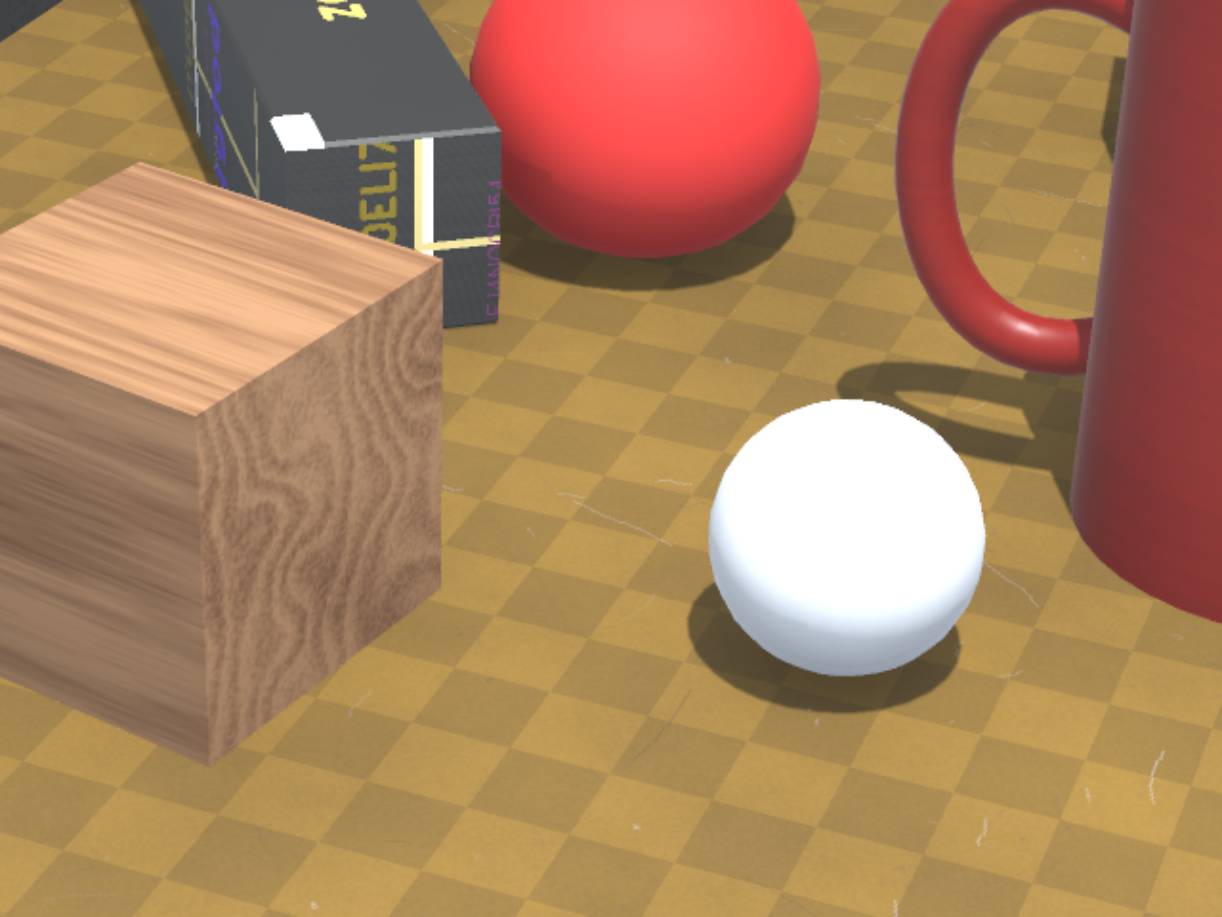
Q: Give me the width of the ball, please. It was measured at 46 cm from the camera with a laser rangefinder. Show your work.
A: Distance ≈ 46.0 cm (given)
Edges: (709, 537), (984, 537)
Apparent size = 984 - 709 = 275 px
Focal length ≈ 3010 px
Real size = distance × apparent size / focal length = 46.0 × 275 / 3010 = 4.2 cm
